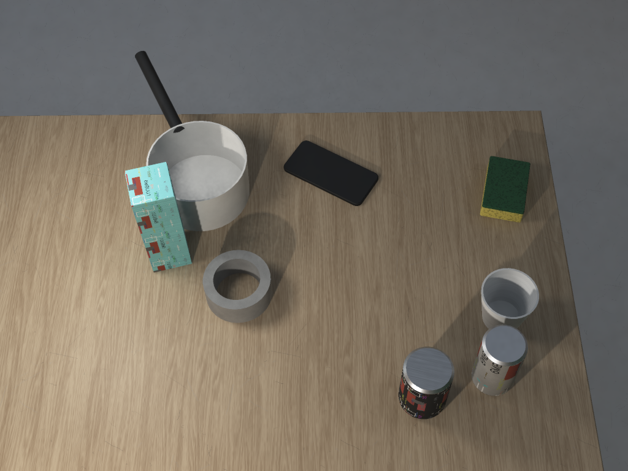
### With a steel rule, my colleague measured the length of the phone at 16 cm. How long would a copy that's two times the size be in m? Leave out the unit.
0.32

